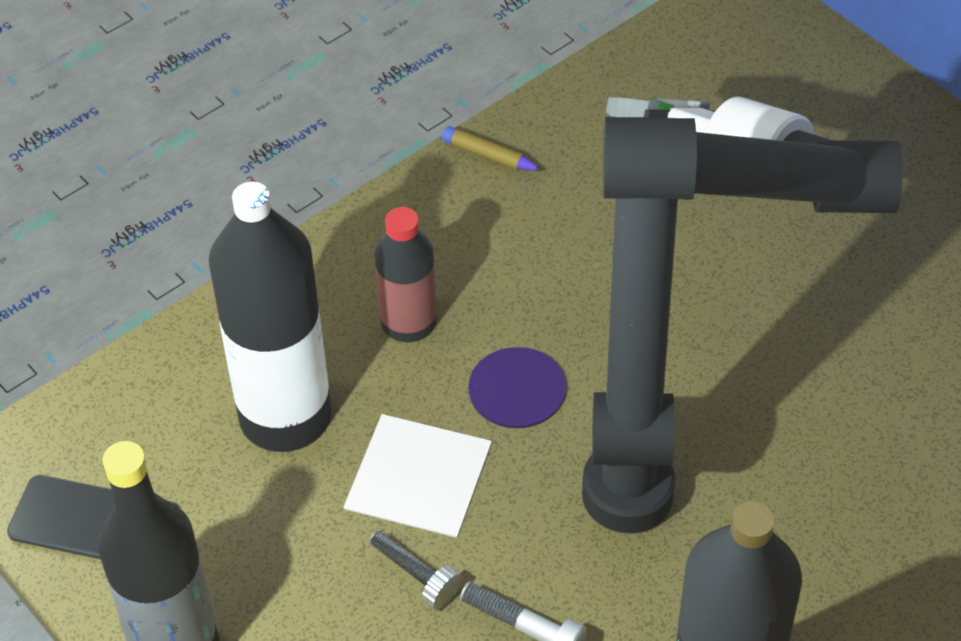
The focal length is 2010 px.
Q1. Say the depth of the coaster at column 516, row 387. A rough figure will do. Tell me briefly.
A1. 1.9 m, roughly.

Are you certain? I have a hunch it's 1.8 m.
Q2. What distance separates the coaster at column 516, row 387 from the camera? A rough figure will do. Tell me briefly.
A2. I'd estimate 1.9 m.

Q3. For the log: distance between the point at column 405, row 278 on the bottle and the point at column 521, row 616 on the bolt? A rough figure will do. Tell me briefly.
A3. approx 0.3 m

